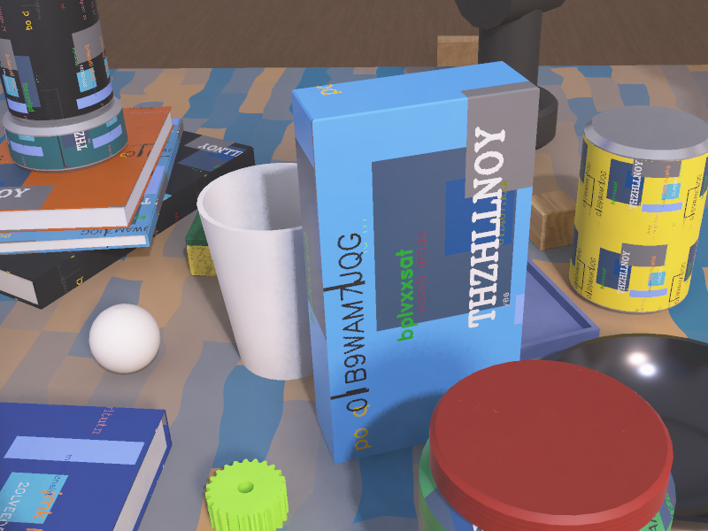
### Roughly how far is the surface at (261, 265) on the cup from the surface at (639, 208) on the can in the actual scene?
about 218 mm

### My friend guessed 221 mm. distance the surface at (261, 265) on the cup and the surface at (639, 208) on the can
about 218 mm

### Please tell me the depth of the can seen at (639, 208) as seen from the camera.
about 510 mm

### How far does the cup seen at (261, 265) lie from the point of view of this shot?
about 459 mm

